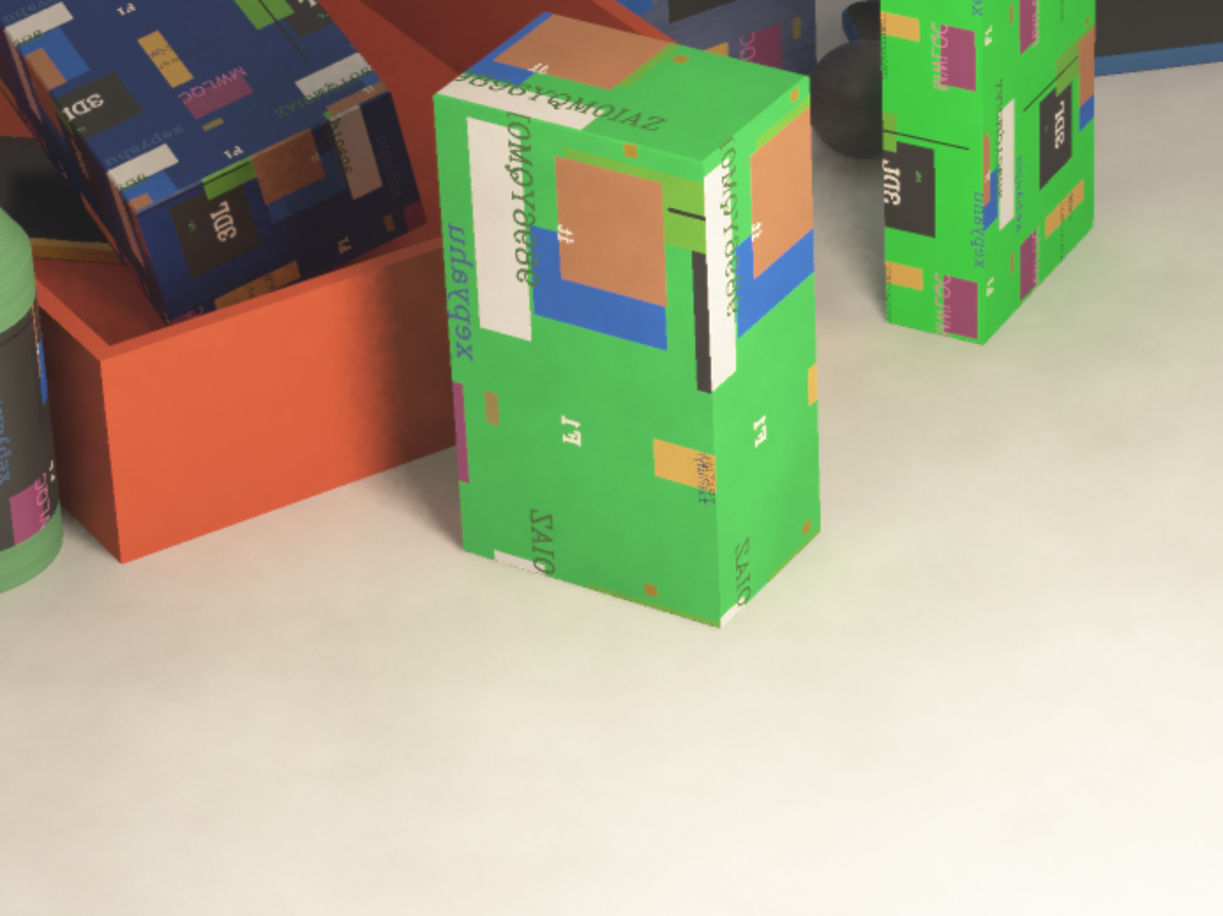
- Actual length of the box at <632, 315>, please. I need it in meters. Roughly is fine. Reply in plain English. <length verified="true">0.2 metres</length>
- The true length of the box at <632, 315>, not its pixel size, is 0.2 metres.
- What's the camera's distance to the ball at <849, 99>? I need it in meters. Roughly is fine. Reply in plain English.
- The ball at <849, 99> sits 2 metres from the camera.
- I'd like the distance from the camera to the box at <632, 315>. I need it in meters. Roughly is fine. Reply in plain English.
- Relative to the camera, the box at <632, 315> sits at a depth of 1.7 metres.
